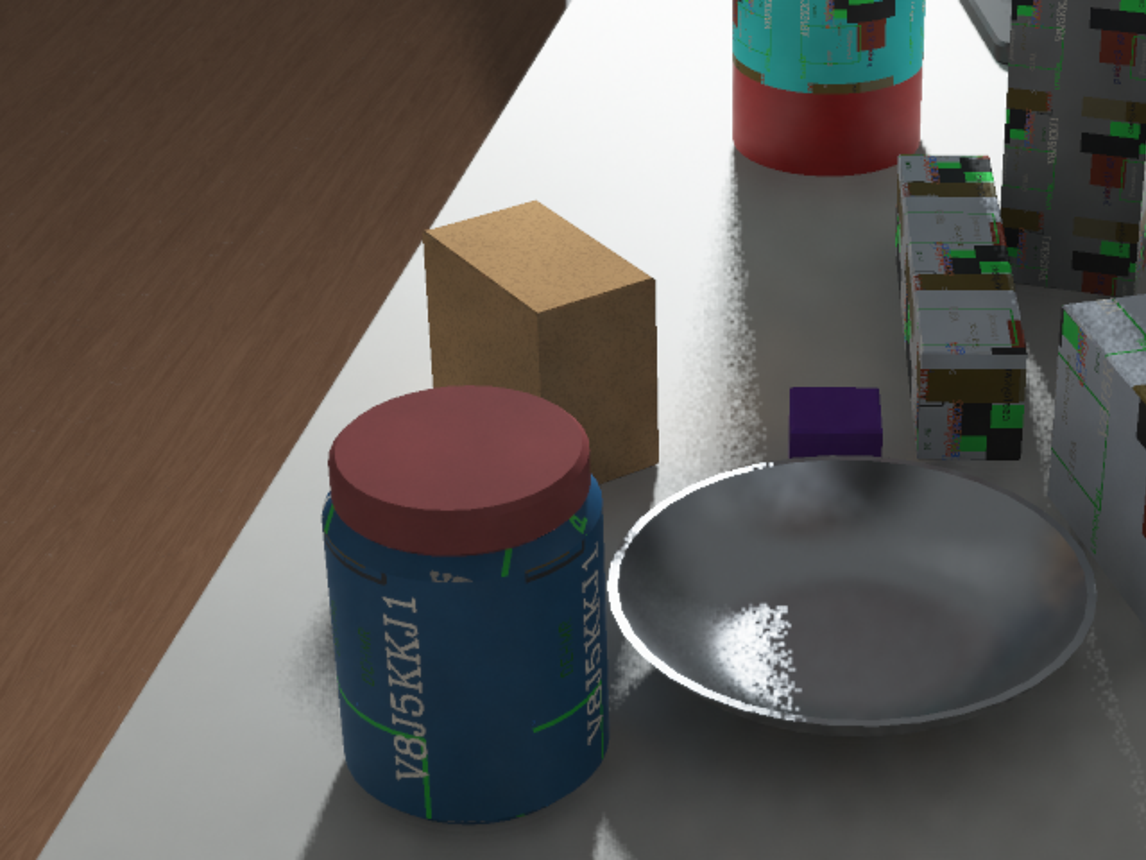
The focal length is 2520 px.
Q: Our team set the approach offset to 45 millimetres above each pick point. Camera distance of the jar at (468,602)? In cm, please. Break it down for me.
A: Physical size ≈ 12.8 cm
Endpoints: (458, 386), (472, 822)
Size in the image = √((472 − 458)² + (822 − 386)²) = 436 px
Depth = focal length × physical size / size in the image = 2520 × 12.8 / 436 = 74.0 cm
